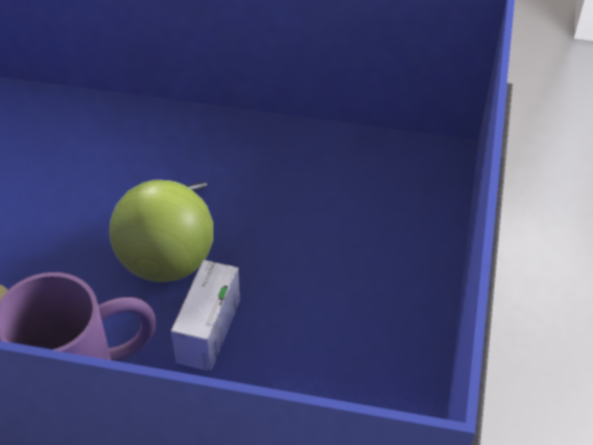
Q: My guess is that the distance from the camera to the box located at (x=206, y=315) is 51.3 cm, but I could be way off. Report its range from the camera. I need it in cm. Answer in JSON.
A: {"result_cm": 70.9}
